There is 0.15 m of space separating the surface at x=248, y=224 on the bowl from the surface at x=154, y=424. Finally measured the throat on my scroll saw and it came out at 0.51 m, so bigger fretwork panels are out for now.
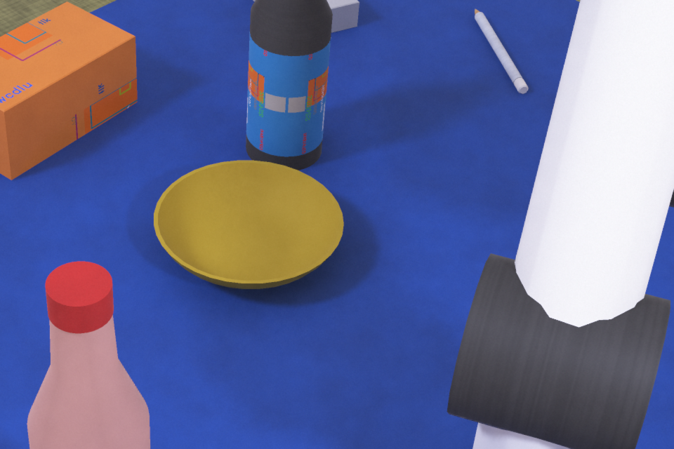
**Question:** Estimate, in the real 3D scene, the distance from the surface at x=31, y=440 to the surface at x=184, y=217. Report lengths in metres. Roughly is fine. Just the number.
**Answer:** 0.26

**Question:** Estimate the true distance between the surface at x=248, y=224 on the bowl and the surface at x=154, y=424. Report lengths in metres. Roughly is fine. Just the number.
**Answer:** 0.15

